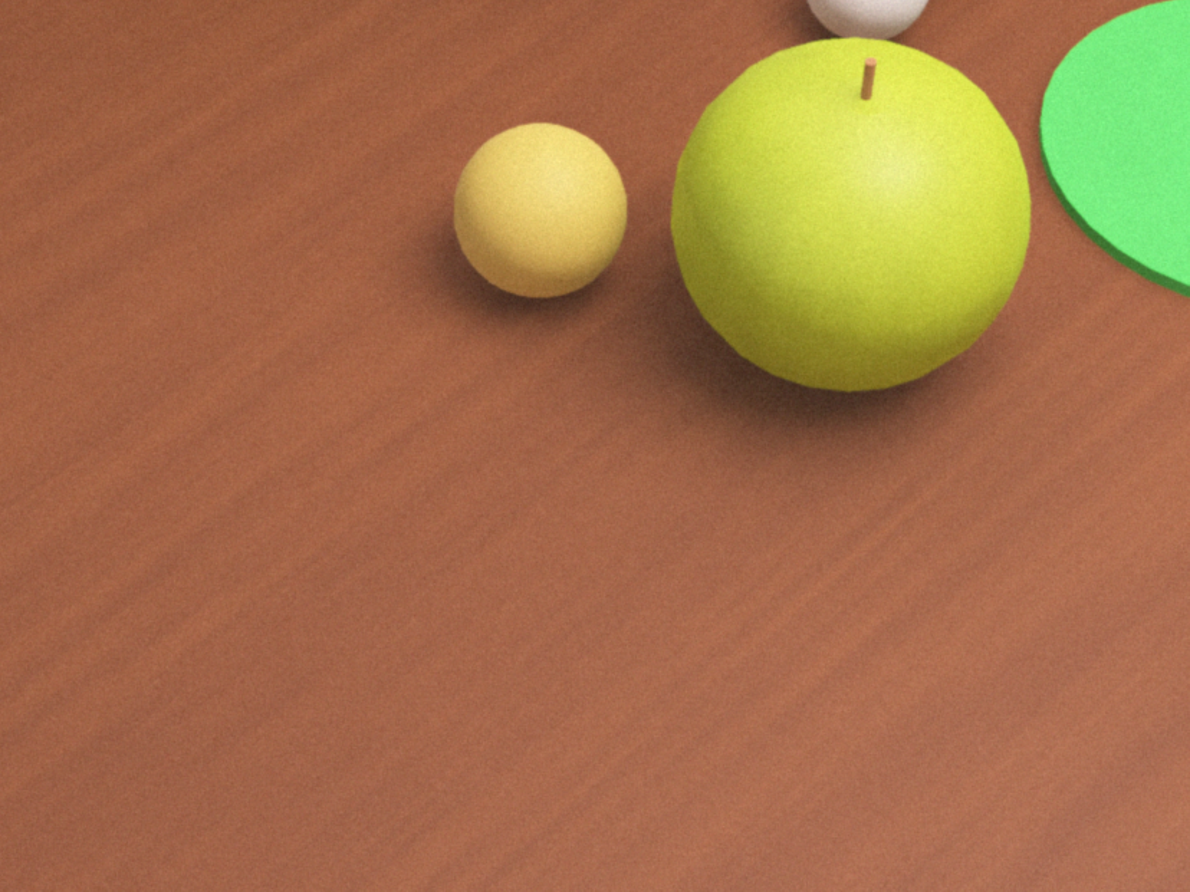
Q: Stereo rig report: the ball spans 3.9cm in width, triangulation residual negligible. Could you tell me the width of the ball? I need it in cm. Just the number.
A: 3.9
